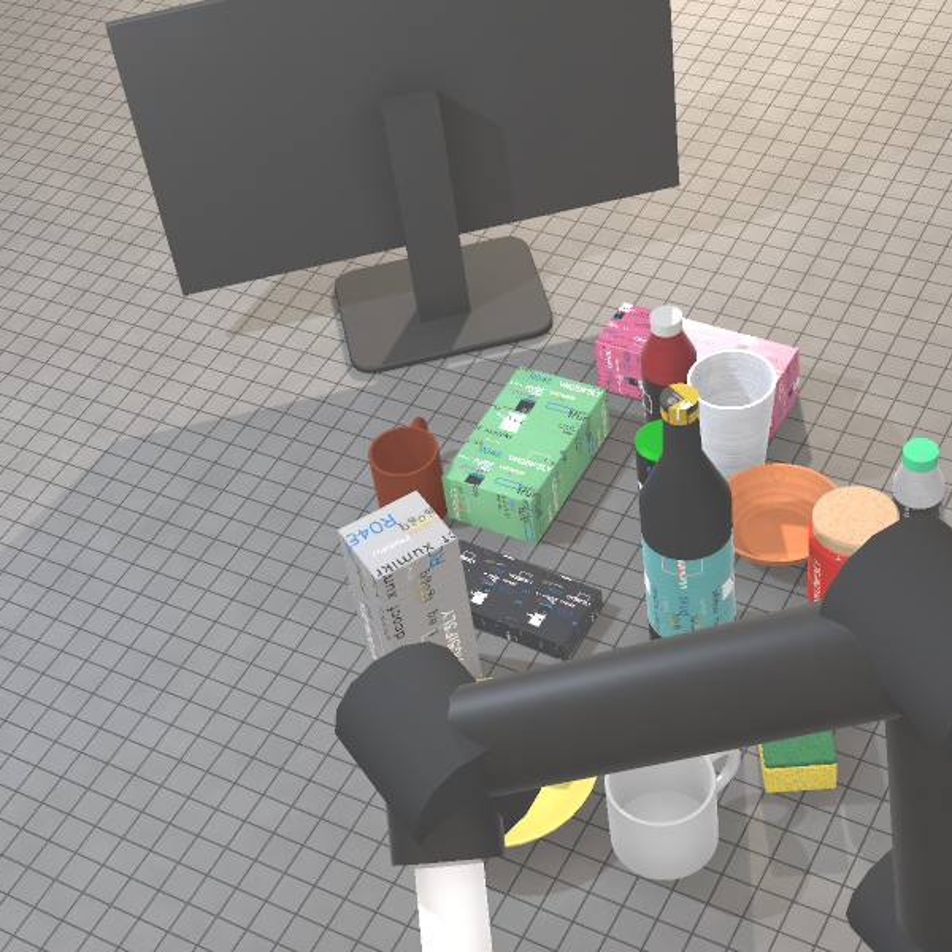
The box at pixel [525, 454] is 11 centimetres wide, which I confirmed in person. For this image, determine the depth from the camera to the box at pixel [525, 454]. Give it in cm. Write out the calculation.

Real size ~ 11.0 cm (your figure)
Edges: (480, 422), (574, 483)
Apparent size = sqrt((574 - 480)**2 + (483 - 422)**2) = 112 px
Focal length ~ 1940 px
Depth = focal length * real size / apparent size = 1940 * 11.0 / 112 = 190.5 cm
